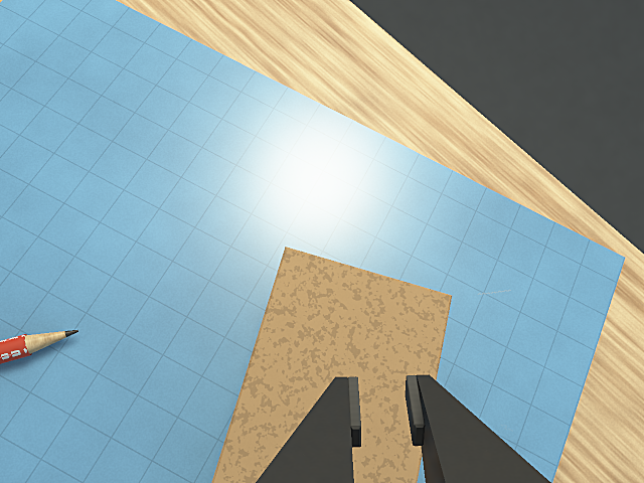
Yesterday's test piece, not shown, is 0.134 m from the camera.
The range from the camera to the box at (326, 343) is 0.238 m.
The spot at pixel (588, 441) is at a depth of 0.271 m.
